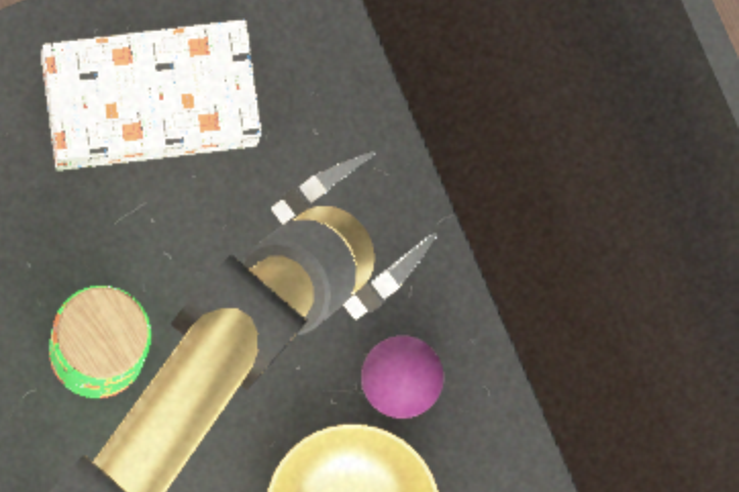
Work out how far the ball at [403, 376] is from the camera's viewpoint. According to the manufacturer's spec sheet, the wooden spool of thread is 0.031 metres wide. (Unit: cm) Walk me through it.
Actual size ≈ 6.4 cm
Opposite edges: (362, 376), (441, 376)
Size in the image = 441 - 362 = 79 px
Focal length ≈ 4440 px
Distance = focal length · actual size / size in the image = 4440 · 6.4 / 79 = 359.7 cm
